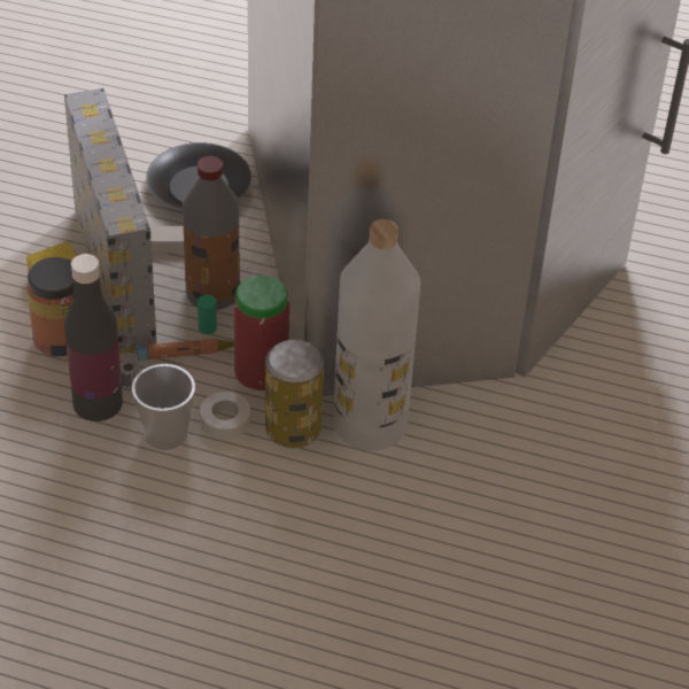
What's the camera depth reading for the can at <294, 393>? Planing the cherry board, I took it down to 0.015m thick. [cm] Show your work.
Actual span ≈ 6.4 cm
Endpoints: (265, 393), (322, 393)
Apparent span = 322 − 265 = 57 px
Focal length ≈ 1800 px
Distance from the camera = focal length × actual span / apparent span = 1800 × 6.4 / 57 = 202.1 cm
